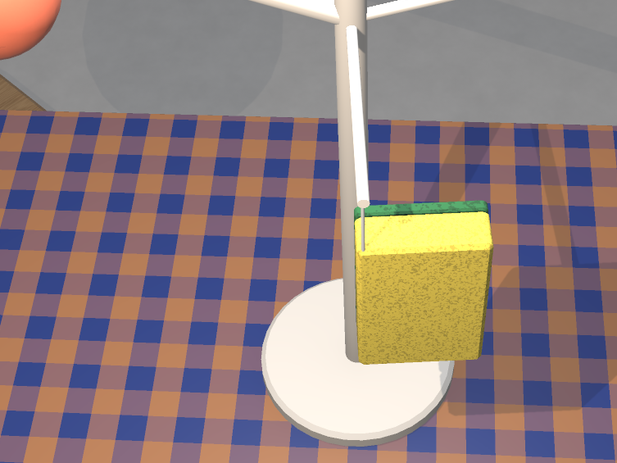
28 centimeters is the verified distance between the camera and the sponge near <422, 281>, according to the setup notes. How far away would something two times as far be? 56 centimeters.
